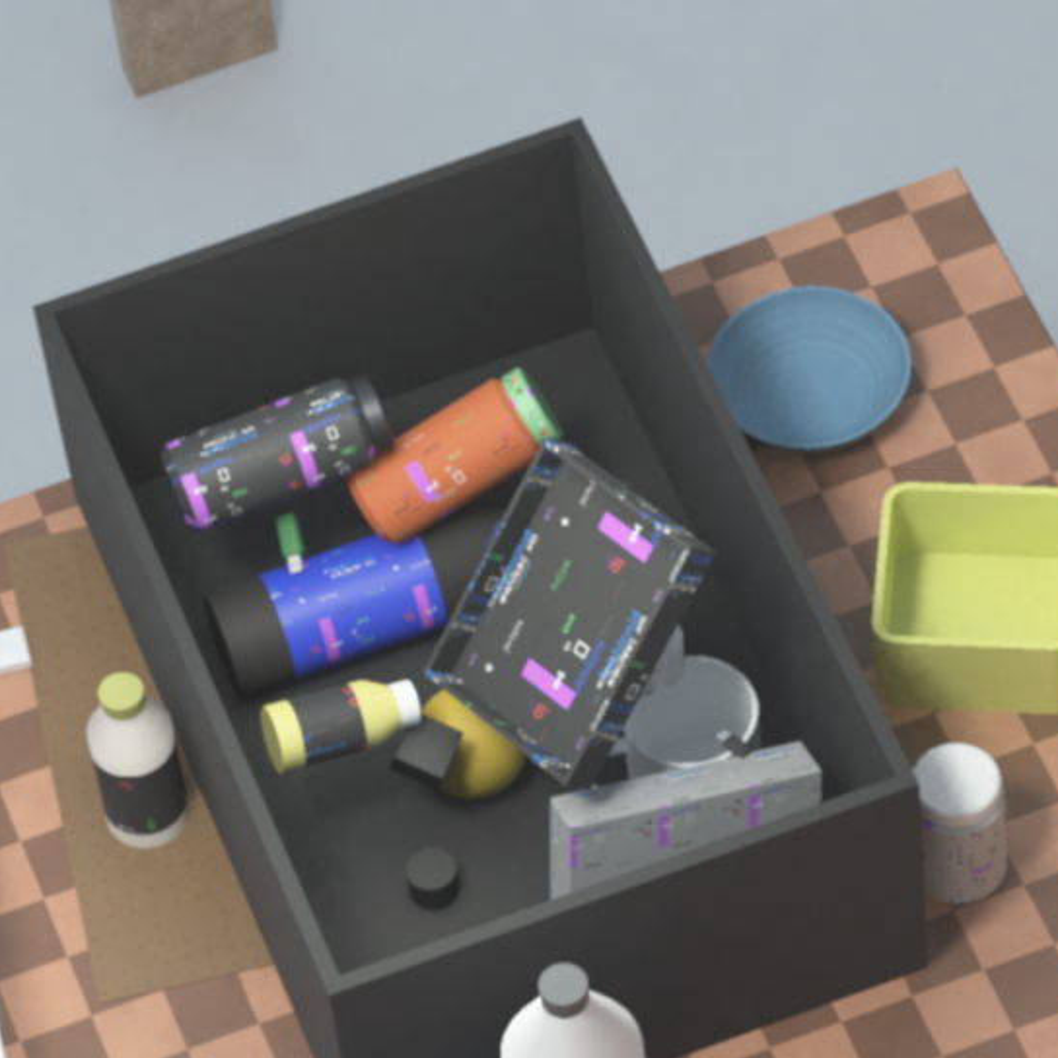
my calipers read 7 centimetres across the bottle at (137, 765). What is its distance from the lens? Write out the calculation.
True span ≈ 7.0 cm (your figure)
Endpoints: (96, 768), (176, 751)
Span in pixels = √((176 - 96)² + (768 - 751)²) = 82 px
Focal length ≈ 6570 px
Distance from the camera = focal length · true span / span in pixels = 6570 · 7.0 / 82 = 560.9 cm
